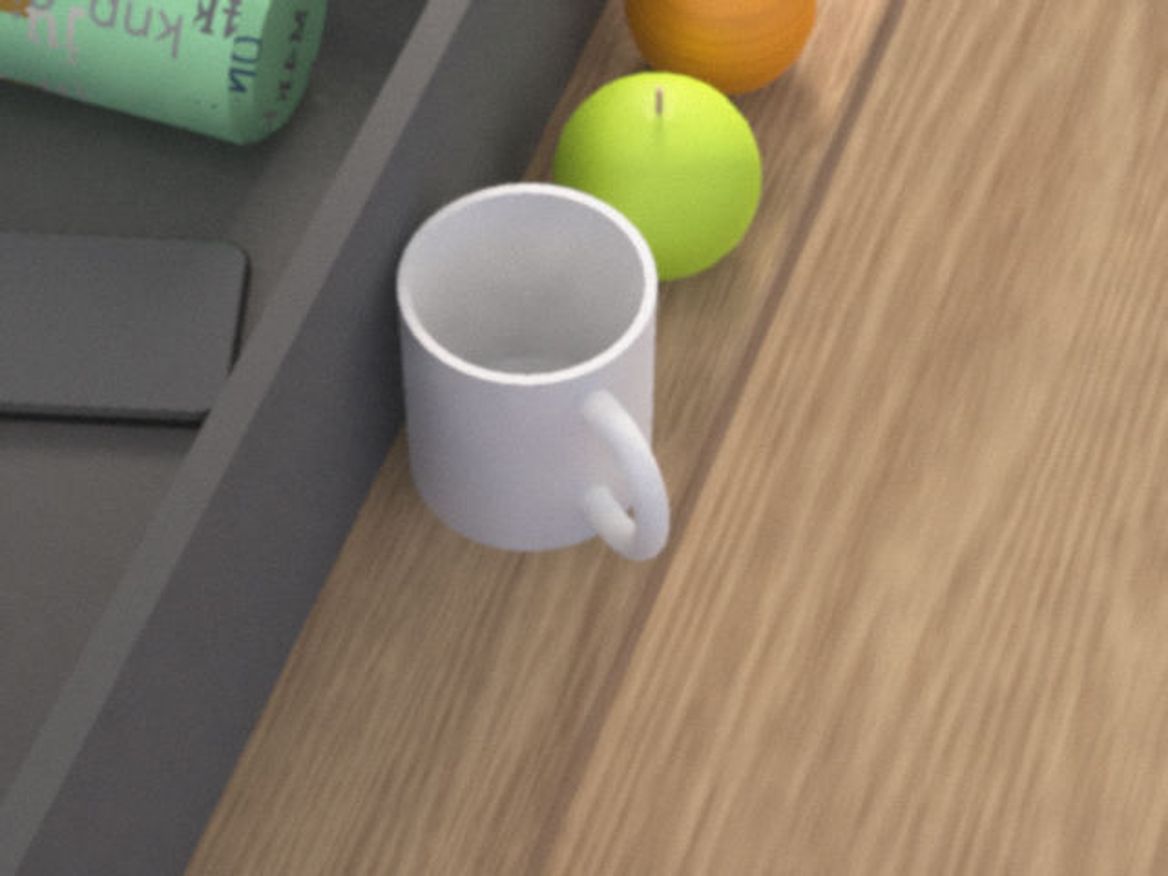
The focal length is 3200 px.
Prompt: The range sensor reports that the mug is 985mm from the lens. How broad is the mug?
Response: about 72mm

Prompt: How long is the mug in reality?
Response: about 110mm

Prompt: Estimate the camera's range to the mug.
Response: 985mm

